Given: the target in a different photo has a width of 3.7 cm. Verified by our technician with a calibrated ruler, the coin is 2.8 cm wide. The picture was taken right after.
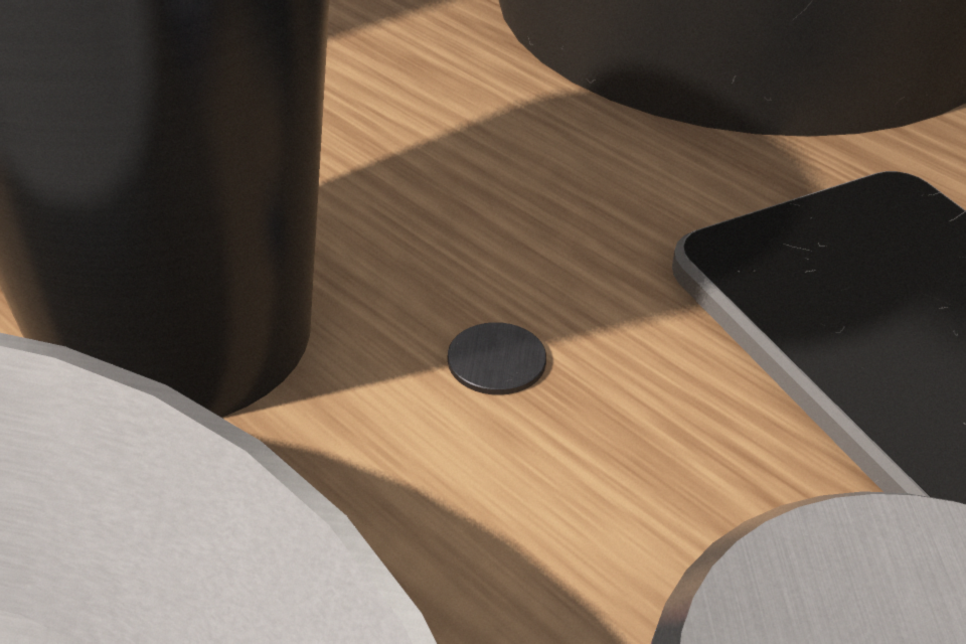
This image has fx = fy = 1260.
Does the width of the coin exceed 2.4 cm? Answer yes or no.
Yes
